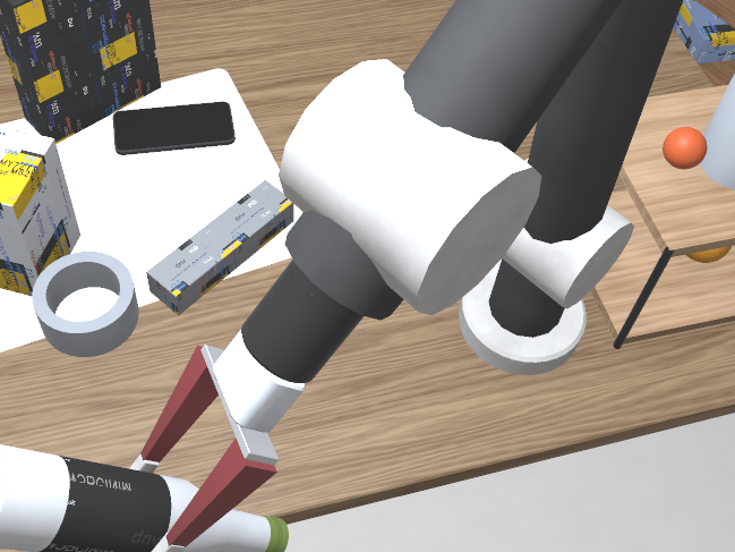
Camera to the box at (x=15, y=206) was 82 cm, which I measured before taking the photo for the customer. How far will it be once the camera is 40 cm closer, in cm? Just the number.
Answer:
42
